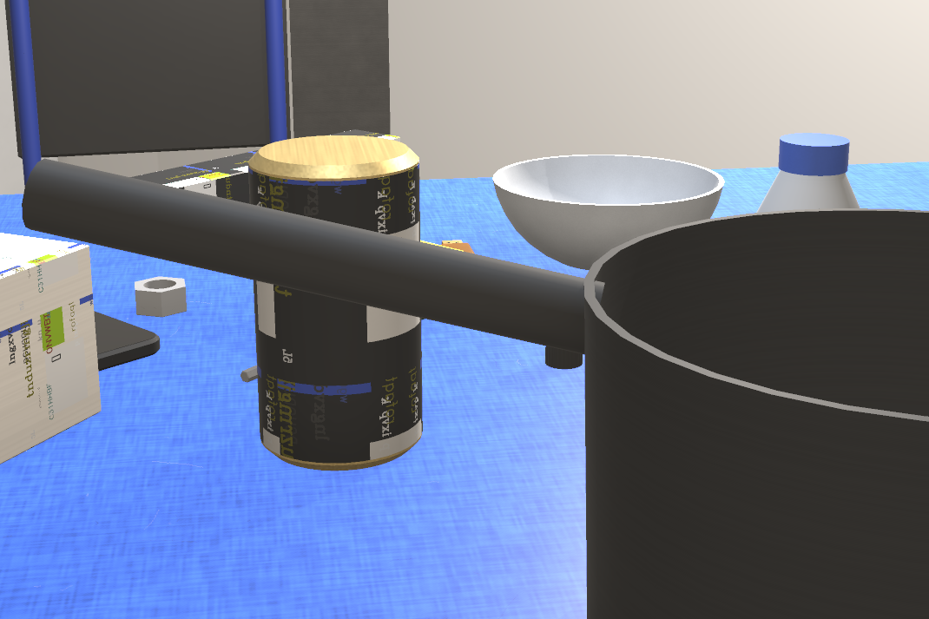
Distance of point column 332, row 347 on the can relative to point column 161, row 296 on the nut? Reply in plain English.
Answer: It's about 22.9cm.
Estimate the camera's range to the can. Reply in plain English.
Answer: Looks like 56.3cm.
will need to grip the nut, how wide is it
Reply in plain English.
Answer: About 2.5cm across.
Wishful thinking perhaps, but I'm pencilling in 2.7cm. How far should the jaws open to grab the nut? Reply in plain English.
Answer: 2.5cm
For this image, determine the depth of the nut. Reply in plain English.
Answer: It's 76.2cm away.
